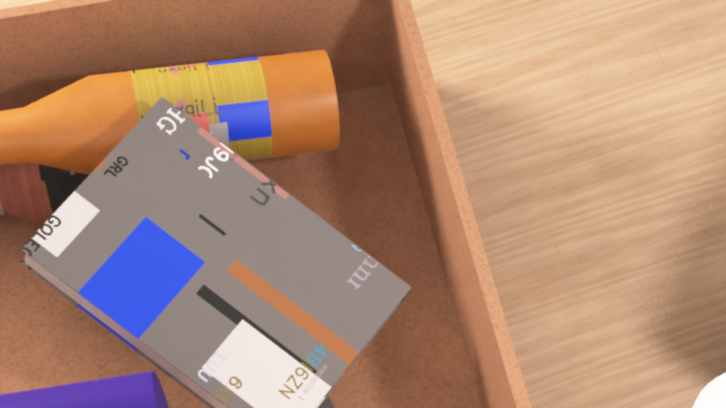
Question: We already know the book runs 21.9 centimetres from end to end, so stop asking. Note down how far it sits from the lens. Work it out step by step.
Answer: True span: about 21.9 cm, as given
Opposite edges: (88, 177), (345, 373)
Span in pixels = sqrt((345 - 88)^2 + (373 - 177)^2) = 323 px
Focal length: about 1900 px
Depth = focal length * true span / span in pixels = 1900 * 21.9 / 323 = 128.8 cm
